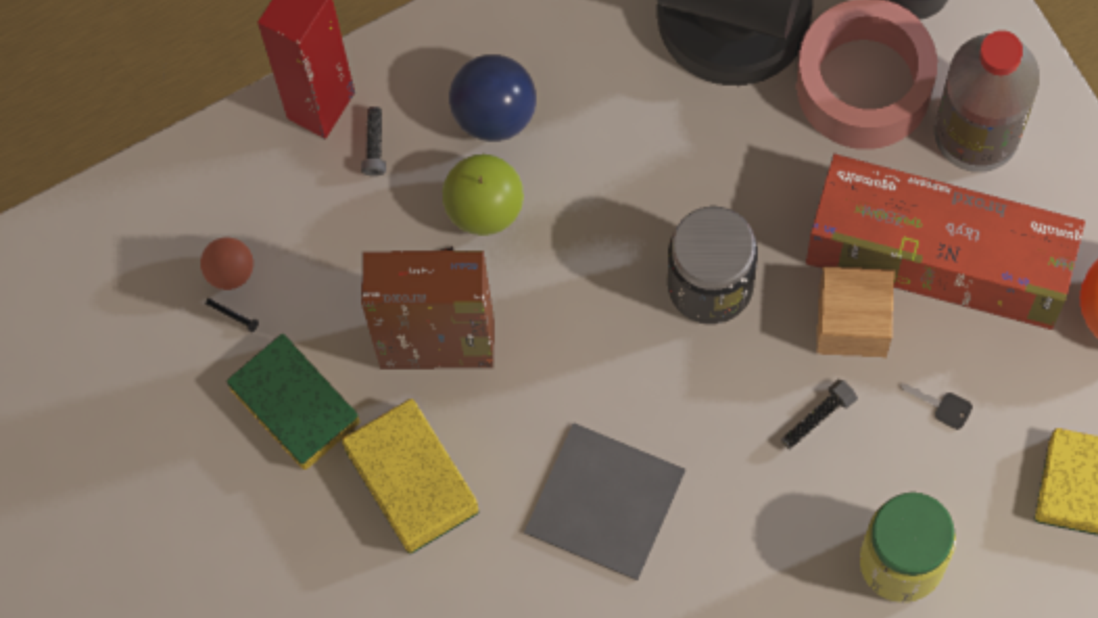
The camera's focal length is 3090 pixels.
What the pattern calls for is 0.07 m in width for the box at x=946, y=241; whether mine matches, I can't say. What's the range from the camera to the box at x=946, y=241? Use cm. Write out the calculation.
Real size ≈ 9.0 cm
Opposite edges: (929, 297), (959, 186)
Apparent size = √((959 − 929)² + (297 − 186)²) = 115 px
Depth = focal length × real size ÷ apparent size = 3090 × 9.0 ÷ 115 = 241.8 cm
